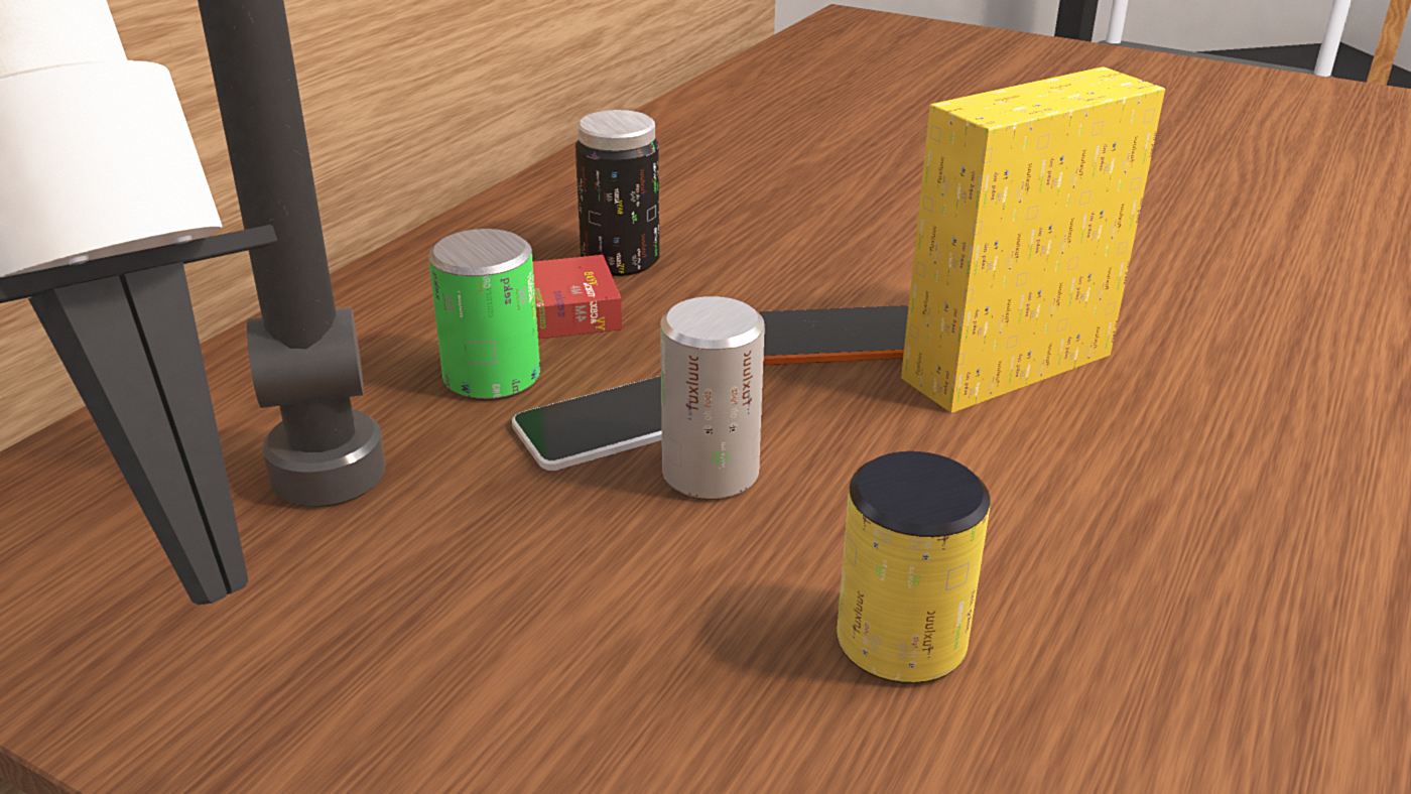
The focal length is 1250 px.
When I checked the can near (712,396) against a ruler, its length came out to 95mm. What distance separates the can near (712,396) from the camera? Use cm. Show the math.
Real span ≈ 9.5 cm (as stated)
Endpoints: (712, 296), (712, 499)
Apparent span = 499 − 296 = 203 px
Distance = focal length × real span / apparent span = 1250 × 9.5 / 203 = 58.5 cm
